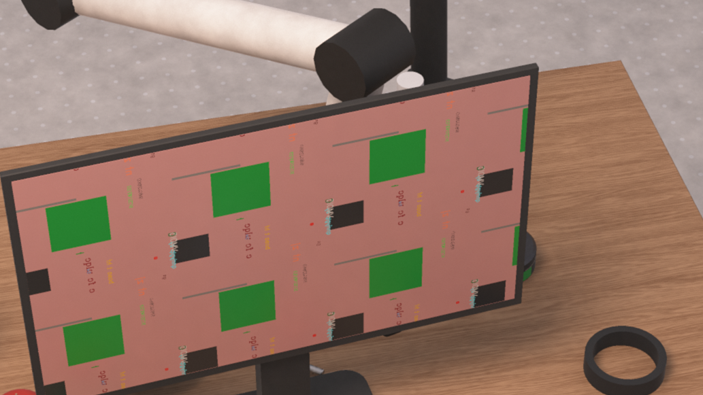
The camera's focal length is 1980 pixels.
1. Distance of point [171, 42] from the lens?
About 4.12 m from the camera.
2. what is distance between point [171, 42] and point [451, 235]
They're about 2.13 m apart.
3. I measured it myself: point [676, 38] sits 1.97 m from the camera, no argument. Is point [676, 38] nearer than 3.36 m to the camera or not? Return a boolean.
true
